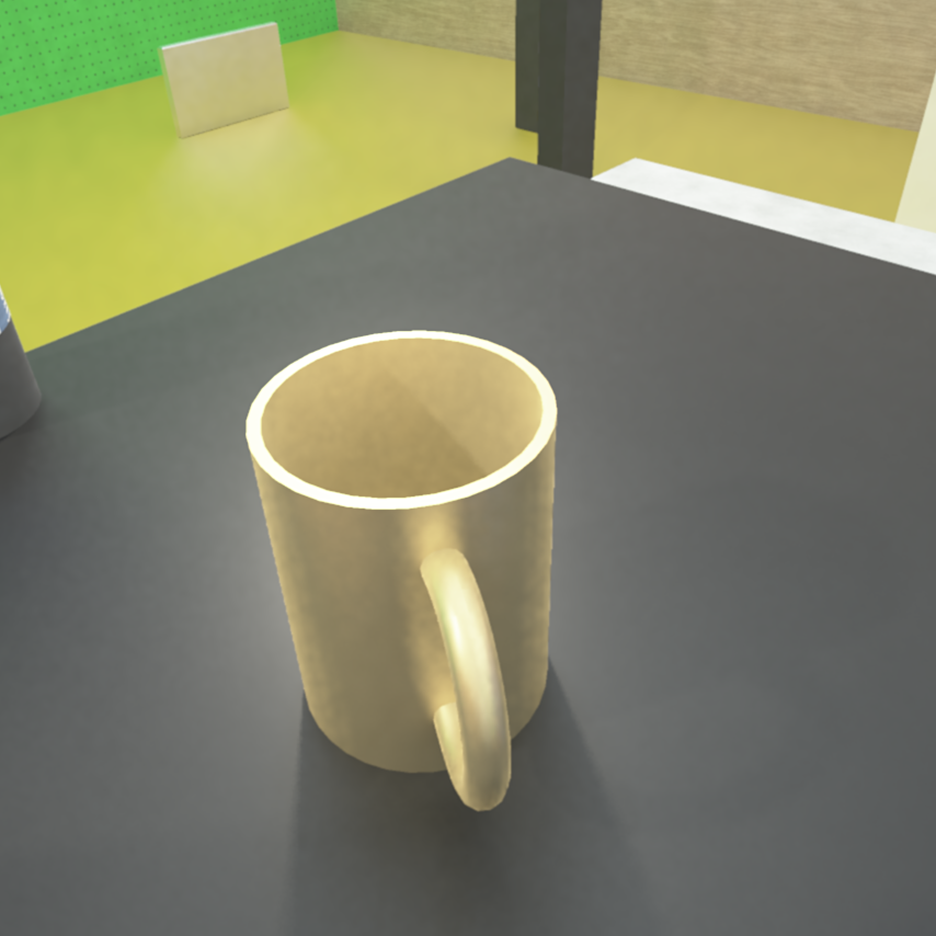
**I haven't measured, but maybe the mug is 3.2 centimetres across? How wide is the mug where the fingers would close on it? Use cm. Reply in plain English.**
Roughly 6.7 centimetres.

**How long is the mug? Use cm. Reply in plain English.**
Around 11.5 centimetres long.

